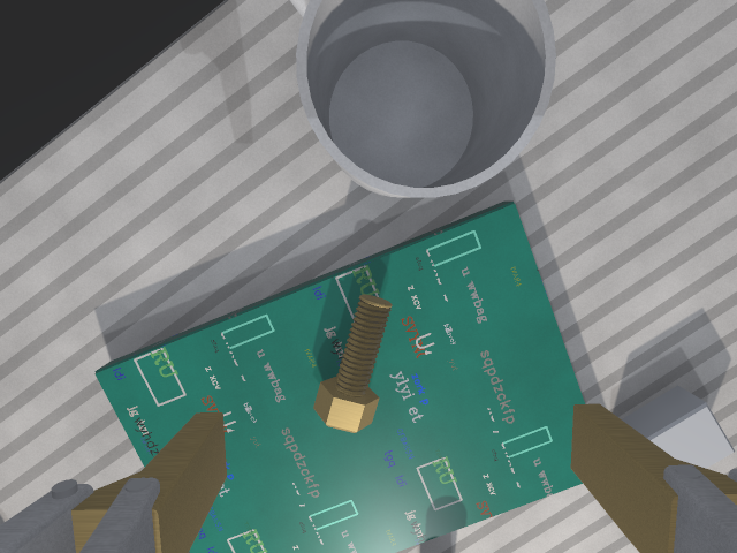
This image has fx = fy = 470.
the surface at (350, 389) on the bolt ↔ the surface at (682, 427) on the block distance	16.5 cm
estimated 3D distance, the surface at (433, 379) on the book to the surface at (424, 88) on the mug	14.1 cm
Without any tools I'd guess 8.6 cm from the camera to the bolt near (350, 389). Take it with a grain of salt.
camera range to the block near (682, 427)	23.2 cm
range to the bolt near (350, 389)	21.3 cm
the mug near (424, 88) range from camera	22.3 cm
